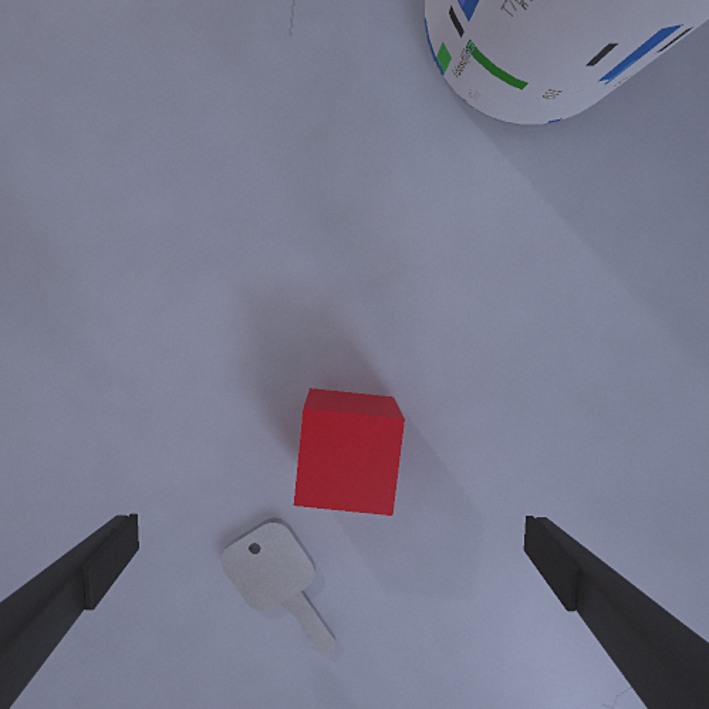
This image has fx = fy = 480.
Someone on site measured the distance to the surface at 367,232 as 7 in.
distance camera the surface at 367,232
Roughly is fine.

7 in

